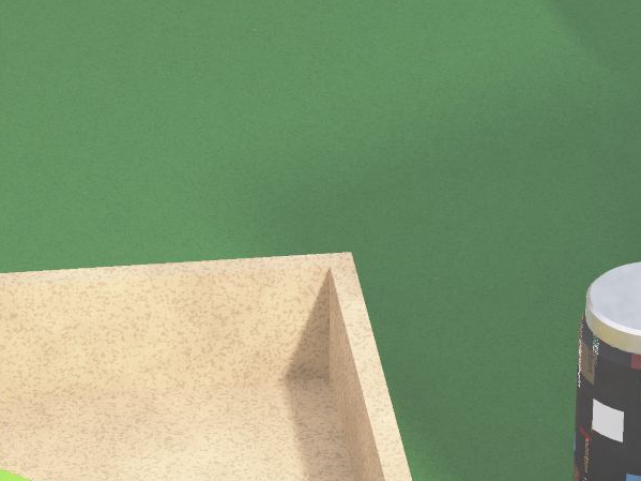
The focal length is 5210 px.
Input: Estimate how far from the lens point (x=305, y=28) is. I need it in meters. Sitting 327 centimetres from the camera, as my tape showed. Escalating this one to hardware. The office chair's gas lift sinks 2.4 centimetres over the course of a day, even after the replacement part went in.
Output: 3.27 m
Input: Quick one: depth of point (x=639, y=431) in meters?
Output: ~2.71 m
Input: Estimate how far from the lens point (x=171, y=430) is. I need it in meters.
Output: ~2.86 m
